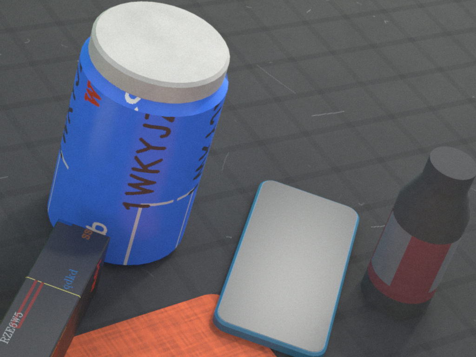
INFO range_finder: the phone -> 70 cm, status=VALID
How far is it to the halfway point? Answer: Going by the figure you gave, it's 35 cm.
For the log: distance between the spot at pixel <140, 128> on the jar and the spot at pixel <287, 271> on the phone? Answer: 12.3 cm
